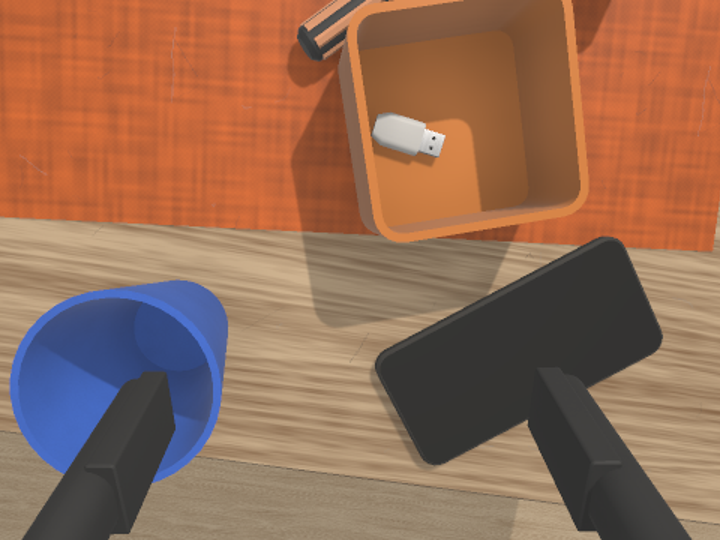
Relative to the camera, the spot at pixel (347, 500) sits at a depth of 1.249 metres.
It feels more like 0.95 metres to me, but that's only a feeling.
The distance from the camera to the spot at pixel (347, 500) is 1.249 metres.
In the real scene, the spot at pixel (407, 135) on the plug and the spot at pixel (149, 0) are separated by 0.152 metres, point to point.
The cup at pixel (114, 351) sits 0.27 metres from the camera.
